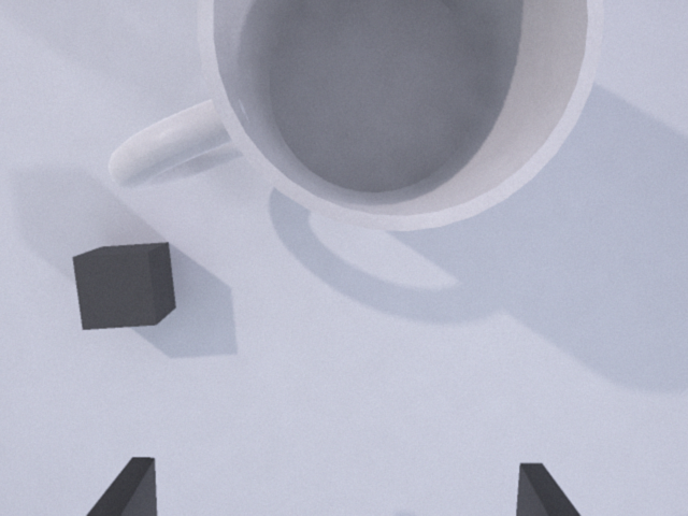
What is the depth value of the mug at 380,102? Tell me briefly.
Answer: Approximately 206 mm.
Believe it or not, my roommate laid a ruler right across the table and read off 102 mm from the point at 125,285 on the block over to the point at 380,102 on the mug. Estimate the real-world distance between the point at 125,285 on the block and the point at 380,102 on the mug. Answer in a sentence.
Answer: The stated value is 102 mm.
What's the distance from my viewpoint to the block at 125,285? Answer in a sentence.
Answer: The camera is 194 mm from the block at 125,285.
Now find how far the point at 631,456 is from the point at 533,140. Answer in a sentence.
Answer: It comes to 159 mm.
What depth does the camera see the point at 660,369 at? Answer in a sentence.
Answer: The camera is 224 mm from the point at 660,369.
